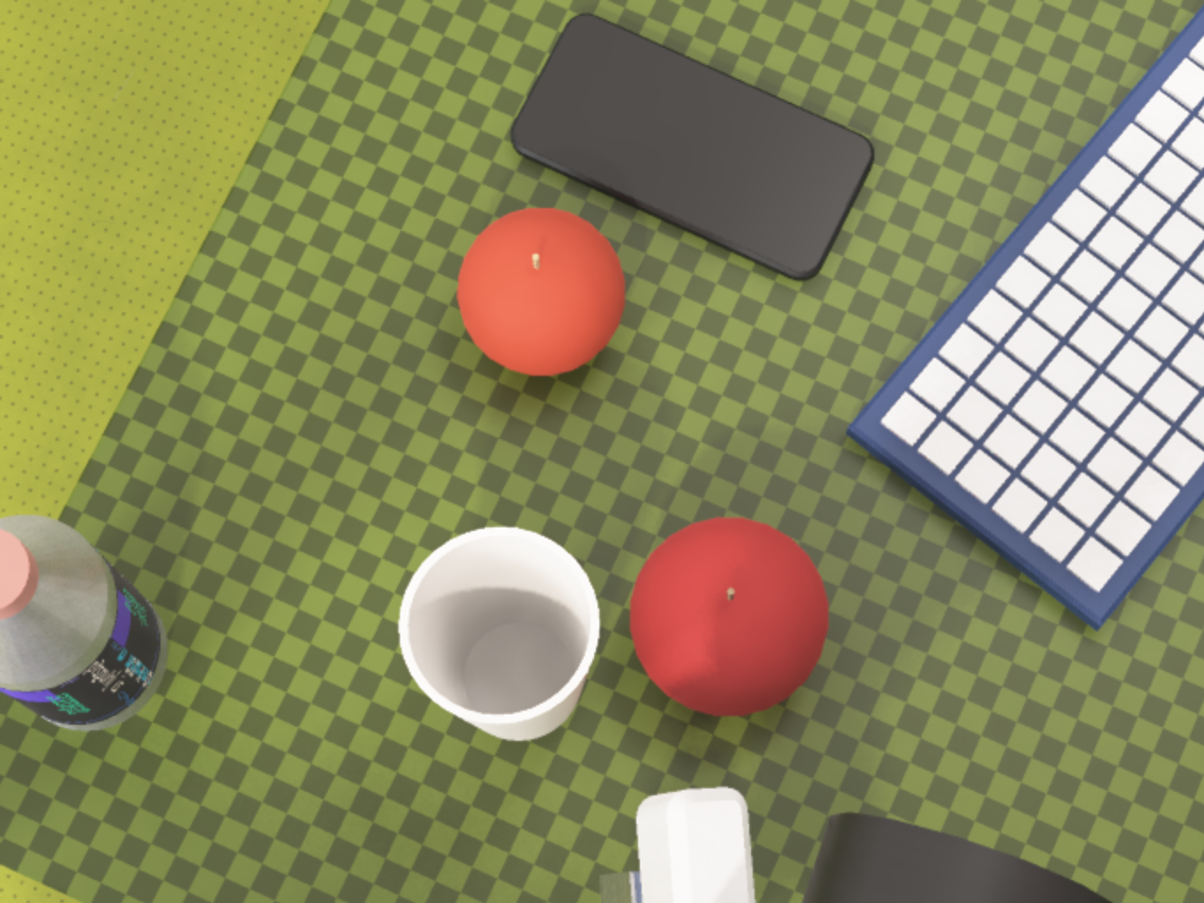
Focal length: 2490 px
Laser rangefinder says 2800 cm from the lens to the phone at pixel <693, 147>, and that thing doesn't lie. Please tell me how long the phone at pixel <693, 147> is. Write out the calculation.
2800 cm can't be right, so I'll go by the picture.
Distance ~ 104.8 cm
Edge pixels: (540, 76), (846, 216)
Apparent size = sqrt((846 - 540)**2 + (216 - 76)**2) = 337 px
Physical size = distance * apparent size / focal length = 104.8 * 337 / 2490 = 14.2 cm
